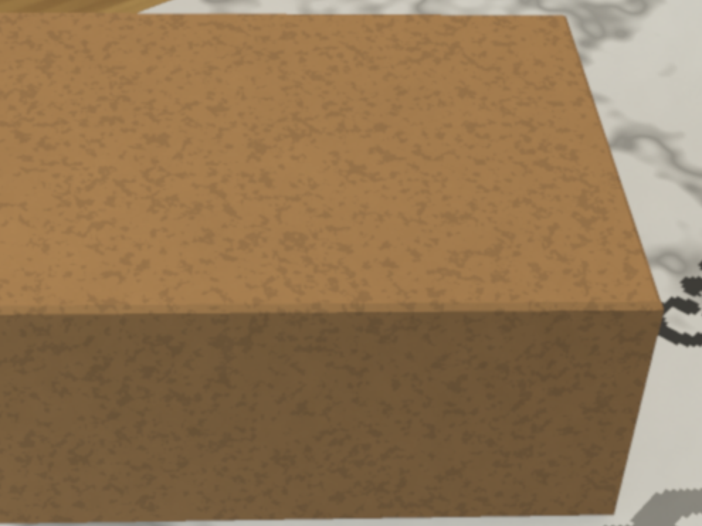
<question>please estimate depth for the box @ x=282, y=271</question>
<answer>254 millimetres</answer>
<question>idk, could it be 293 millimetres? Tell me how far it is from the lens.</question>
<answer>254 millimetres</answer>
